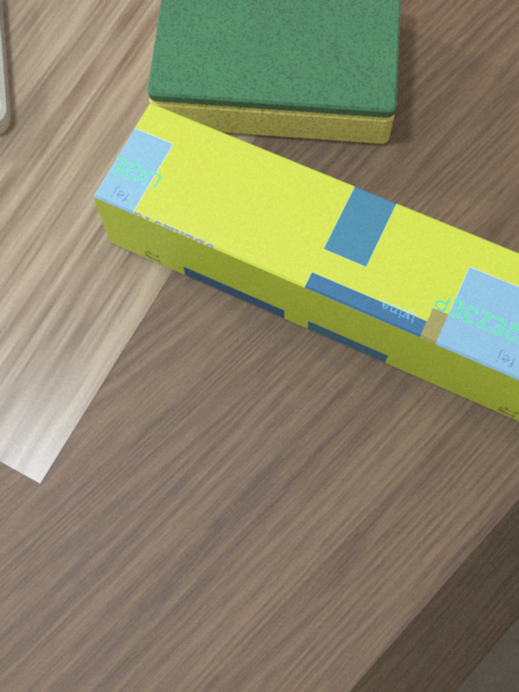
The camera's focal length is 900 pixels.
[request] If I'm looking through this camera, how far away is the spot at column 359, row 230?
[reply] 35.1 centimeters
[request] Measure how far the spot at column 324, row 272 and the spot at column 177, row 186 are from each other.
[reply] 6.8 centimeters
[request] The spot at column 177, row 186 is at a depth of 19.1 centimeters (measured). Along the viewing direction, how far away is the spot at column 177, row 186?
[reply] 19.1 centimeters
